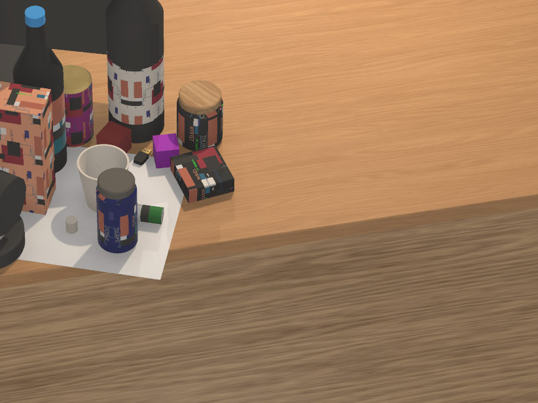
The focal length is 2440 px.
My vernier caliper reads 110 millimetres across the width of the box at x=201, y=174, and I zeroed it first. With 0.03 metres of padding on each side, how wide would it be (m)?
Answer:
0.17
